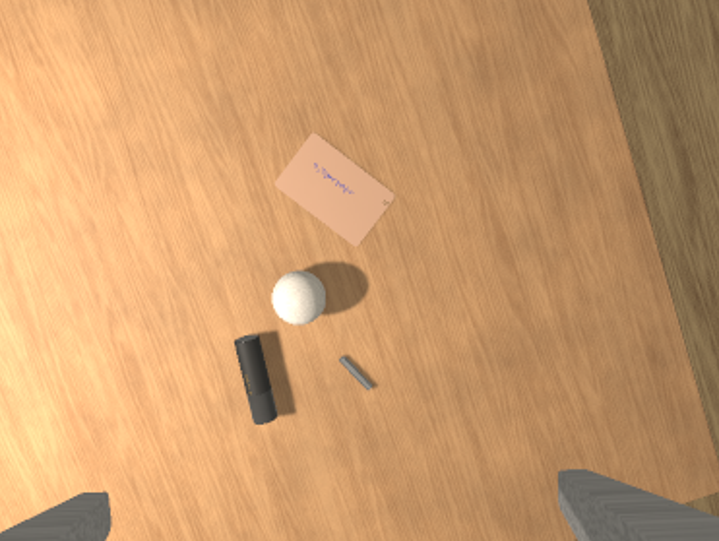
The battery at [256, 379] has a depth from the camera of 425 mm.
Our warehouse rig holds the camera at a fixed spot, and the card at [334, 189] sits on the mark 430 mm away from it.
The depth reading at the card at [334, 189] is 430 mm.
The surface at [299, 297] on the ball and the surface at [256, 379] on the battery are 82 mm apart.
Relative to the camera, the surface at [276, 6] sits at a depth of 405 mm.
